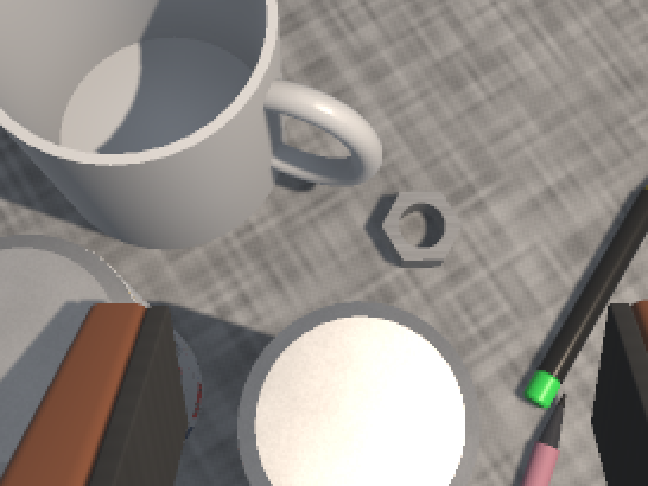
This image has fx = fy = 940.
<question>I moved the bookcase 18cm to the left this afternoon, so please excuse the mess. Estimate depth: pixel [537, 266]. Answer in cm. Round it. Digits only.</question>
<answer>35</answer>
